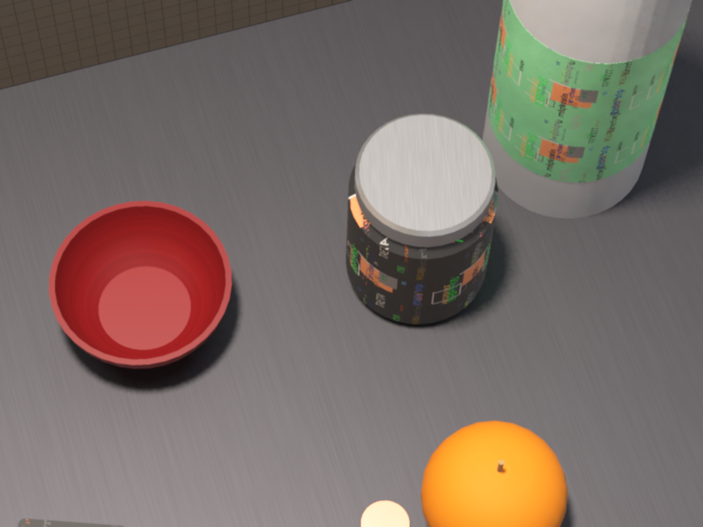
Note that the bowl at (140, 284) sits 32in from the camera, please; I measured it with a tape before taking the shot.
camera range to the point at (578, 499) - 30.7in
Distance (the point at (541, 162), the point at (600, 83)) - 2.6in
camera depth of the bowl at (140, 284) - 32in
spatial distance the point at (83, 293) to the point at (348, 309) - 4.1in
